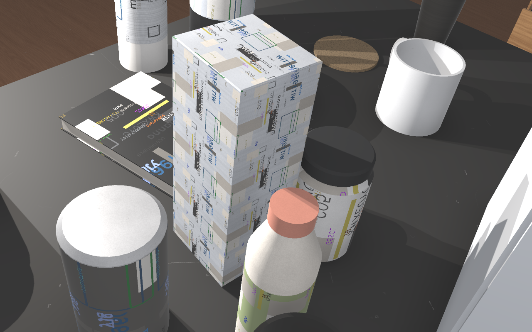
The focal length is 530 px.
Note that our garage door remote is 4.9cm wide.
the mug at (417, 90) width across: 7.9cm.
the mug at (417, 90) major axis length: 11.6cm.
